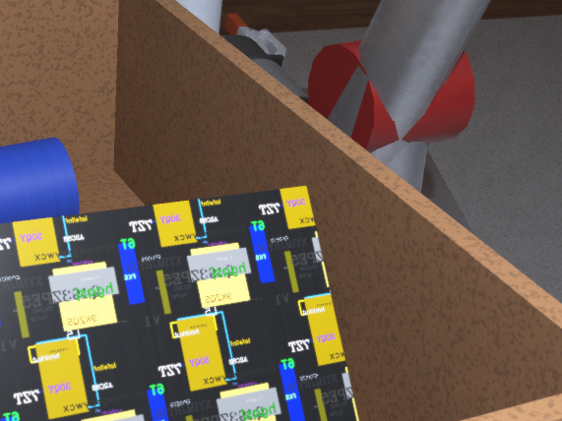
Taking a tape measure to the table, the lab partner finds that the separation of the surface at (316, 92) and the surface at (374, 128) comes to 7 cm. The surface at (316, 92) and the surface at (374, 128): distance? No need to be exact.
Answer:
Using the given value, 7 cm.
